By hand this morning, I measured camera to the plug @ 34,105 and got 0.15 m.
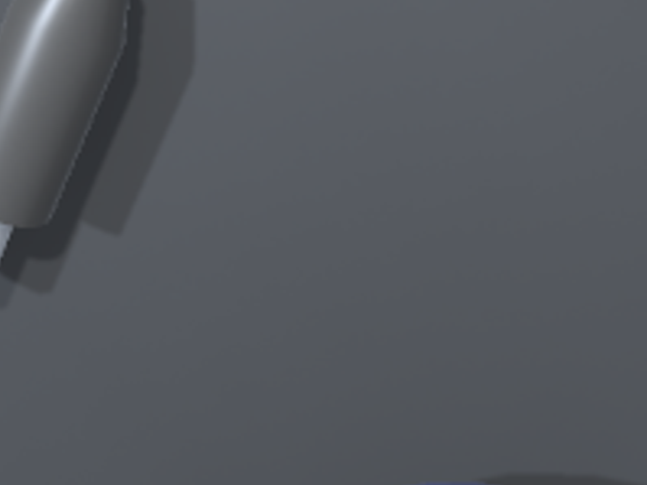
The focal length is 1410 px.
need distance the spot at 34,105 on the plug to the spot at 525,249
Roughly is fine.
0.06 m.
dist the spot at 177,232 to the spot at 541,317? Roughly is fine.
0.05 m.
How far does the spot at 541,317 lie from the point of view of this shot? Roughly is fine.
0.17 m.
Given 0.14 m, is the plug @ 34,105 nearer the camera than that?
No.
